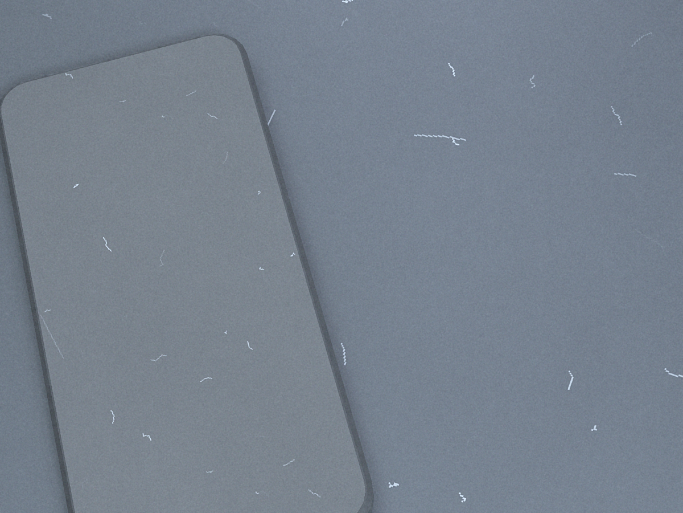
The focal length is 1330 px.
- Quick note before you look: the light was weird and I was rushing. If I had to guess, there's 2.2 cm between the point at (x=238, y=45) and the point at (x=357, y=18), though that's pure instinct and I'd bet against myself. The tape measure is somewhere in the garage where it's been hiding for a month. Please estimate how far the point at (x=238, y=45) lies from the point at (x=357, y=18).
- 3.9 cm
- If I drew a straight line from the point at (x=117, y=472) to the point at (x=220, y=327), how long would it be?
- 4.7 cm
